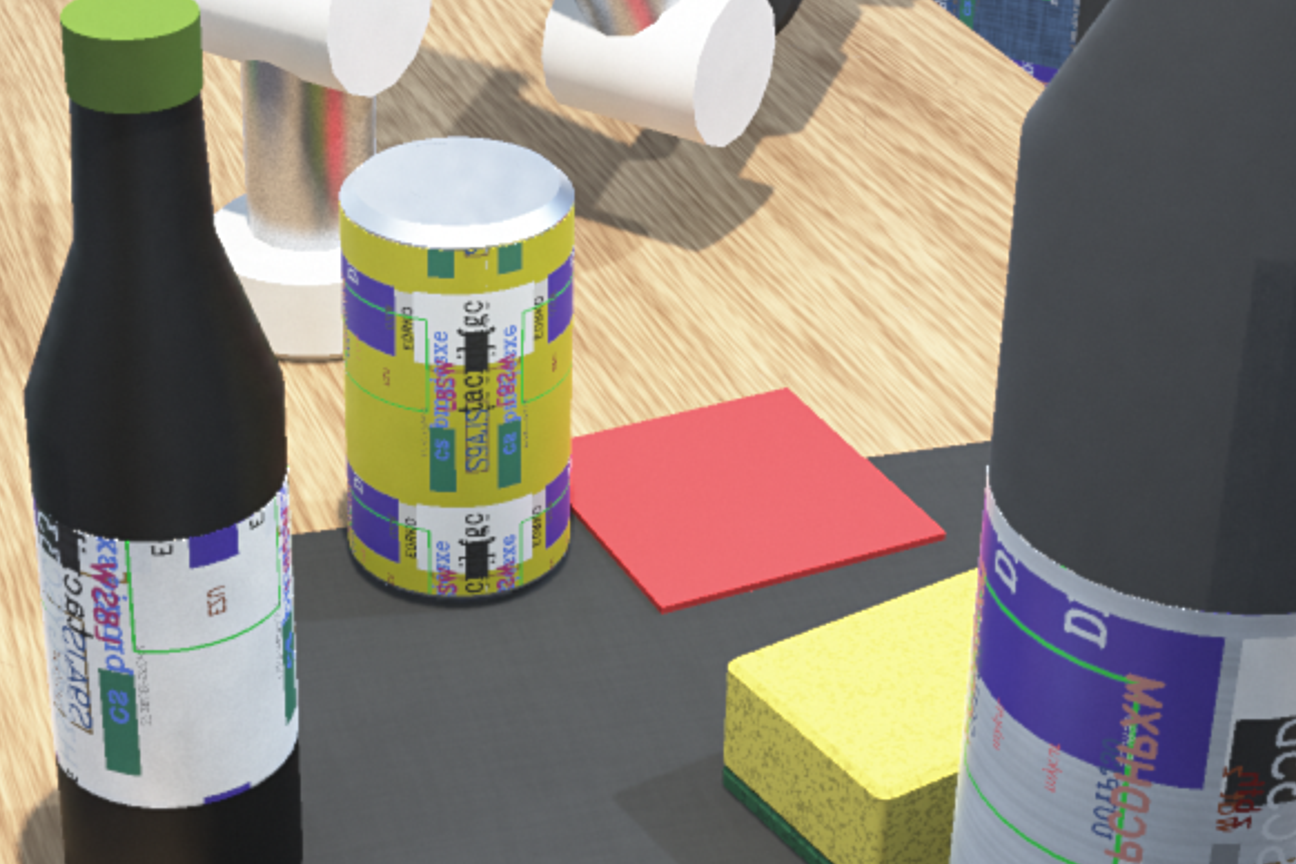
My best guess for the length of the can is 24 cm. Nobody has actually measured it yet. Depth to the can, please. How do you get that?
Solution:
True size ~ 13.3 cm
Edges: (456, 139), (456, 600)
Size in the image = 600 - 139 = 461 px
Focal length ~ 2760 px
Depth = focal length * true size / size in the image = 2760 * 13.3 / 461 = 79.6 cm
